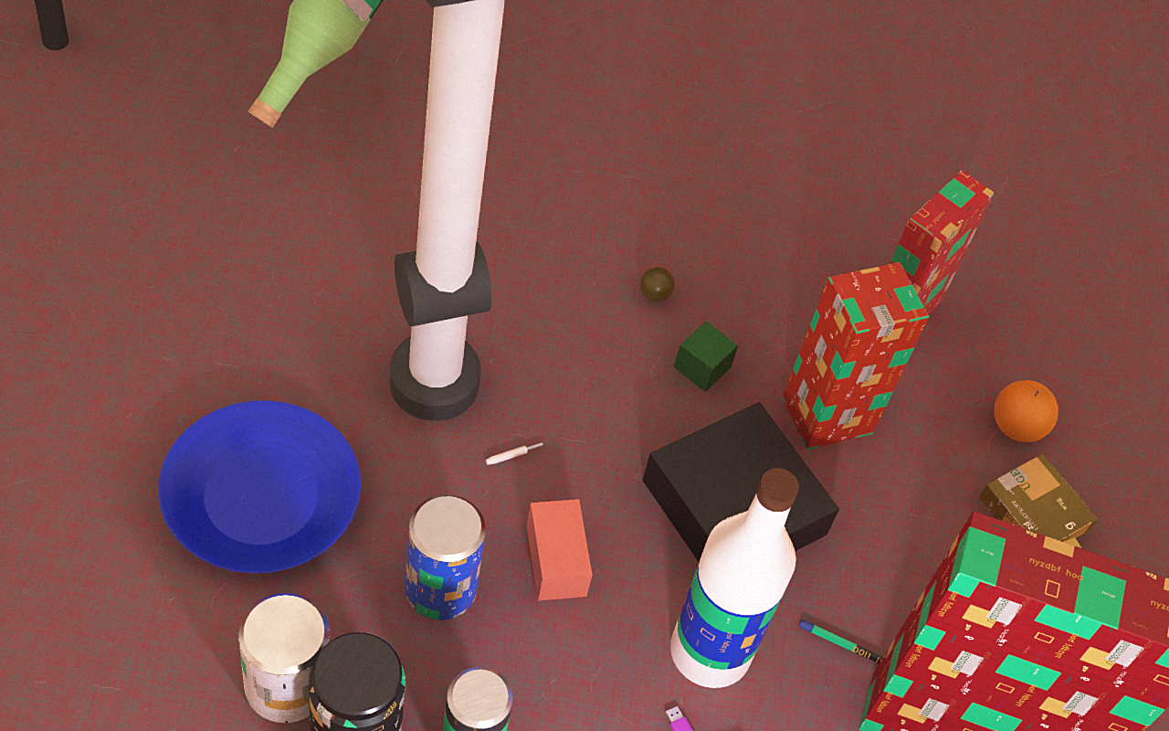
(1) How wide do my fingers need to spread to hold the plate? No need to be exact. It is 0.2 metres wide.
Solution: 0.2 metres
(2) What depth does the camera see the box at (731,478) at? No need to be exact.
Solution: 1.8 metres
